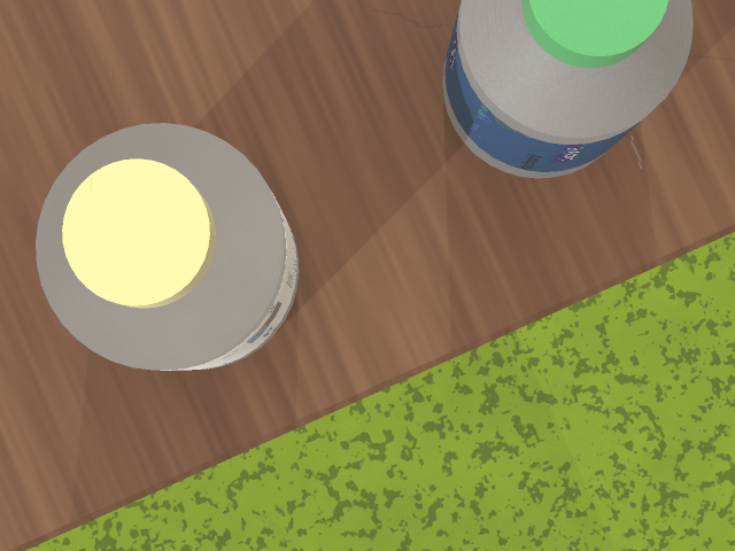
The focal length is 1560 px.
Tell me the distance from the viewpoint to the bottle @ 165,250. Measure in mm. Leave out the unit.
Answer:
316
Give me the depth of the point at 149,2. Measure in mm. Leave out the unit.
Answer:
441
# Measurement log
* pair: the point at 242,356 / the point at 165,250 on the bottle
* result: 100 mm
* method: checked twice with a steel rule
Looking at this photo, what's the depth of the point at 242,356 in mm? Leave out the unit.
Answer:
396
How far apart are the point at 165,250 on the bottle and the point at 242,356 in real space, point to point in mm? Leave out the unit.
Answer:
100
